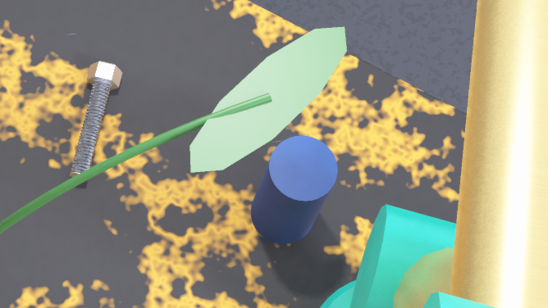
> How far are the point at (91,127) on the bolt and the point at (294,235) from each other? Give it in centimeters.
14.7 centimeters
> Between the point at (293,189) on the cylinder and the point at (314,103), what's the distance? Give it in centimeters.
13.1 centimeters
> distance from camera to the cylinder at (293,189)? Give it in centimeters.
101.1 centimeters
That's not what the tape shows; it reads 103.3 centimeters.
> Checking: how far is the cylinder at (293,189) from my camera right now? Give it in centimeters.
103.3 centimeters
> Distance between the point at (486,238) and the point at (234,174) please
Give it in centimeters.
44.5 centimeters
